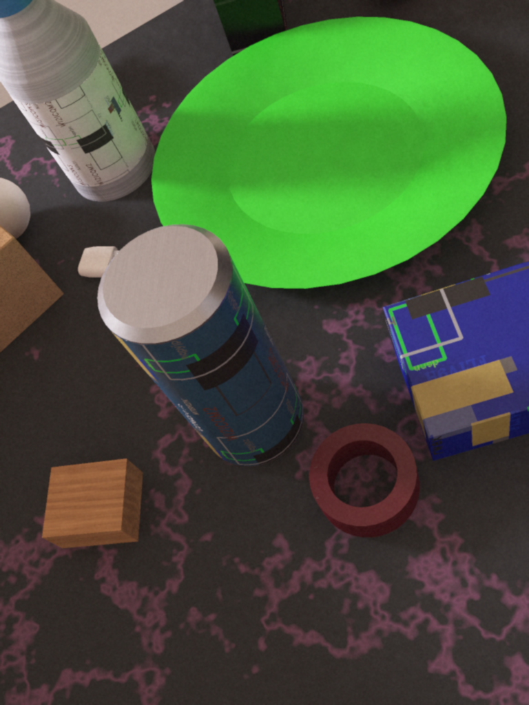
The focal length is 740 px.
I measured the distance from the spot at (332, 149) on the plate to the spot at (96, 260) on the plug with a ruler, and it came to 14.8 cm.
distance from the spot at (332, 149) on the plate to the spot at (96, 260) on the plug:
14.8 cm
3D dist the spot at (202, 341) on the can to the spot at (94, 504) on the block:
12.5 cm
